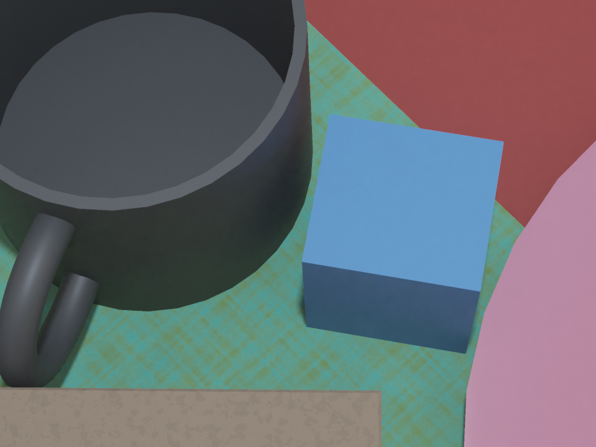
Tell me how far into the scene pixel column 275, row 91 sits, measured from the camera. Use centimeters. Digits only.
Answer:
50
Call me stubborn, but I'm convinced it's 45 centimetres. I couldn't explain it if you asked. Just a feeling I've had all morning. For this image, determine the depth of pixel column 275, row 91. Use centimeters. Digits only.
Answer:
50
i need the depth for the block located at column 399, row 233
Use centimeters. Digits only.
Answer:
43
